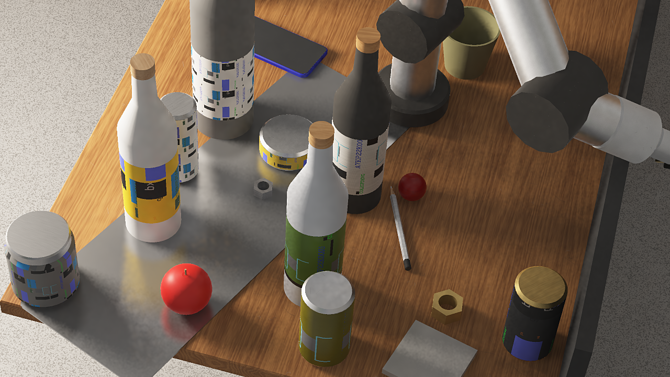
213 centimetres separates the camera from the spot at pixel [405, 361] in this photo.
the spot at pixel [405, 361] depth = 213 centimetres
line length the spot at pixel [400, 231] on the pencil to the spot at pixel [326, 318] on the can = 31 centimetres
